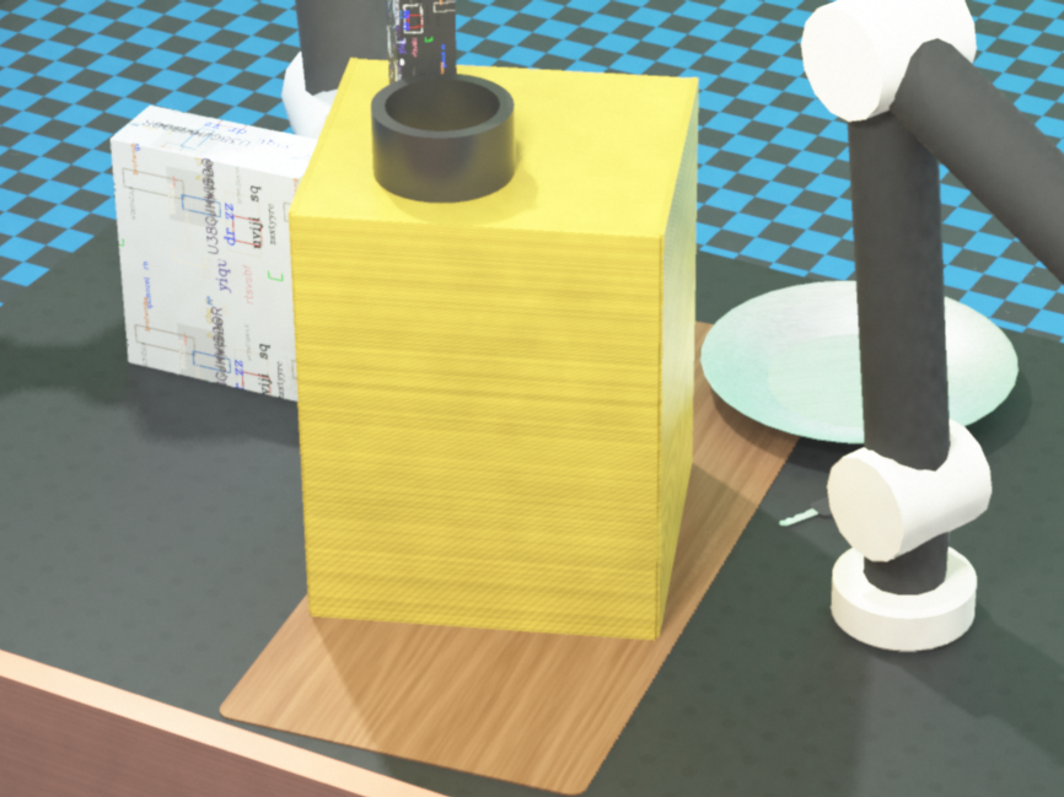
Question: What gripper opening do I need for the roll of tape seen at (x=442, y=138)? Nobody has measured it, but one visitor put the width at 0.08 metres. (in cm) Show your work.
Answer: Depth ≈ 236.6 cm
Edges: (372, 139), (514, 136)
Size in the image = √((514 − 372)² + (139 − 136)²) = 142 px
Focal length ≈ 3610 px
Actual size = depth × size in the image ÷ focal length = 236.6 × 142 ÷ 3610 = 9.3 cm
